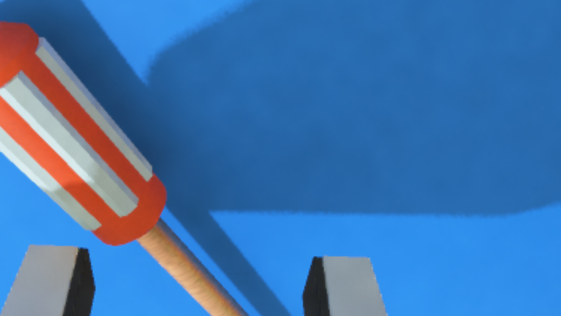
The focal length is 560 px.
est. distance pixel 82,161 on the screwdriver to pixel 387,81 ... 58 mm
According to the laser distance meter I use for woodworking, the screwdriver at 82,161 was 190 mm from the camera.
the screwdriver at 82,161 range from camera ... 190 mm
